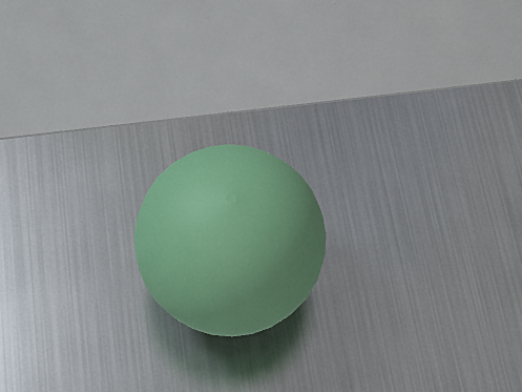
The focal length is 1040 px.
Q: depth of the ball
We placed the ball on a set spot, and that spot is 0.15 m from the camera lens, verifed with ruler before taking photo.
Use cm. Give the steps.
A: Distance = 15.0 cm, as given
No estimate is needed, so the answer is 15.0 cm.
